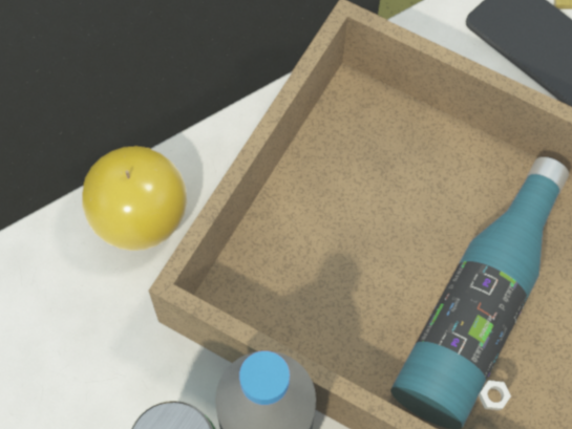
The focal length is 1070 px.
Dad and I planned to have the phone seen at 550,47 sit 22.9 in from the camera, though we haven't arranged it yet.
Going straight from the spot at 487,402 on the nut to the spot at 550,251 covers 6.4 in.
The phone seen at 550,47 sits 37.7 in from the camera.
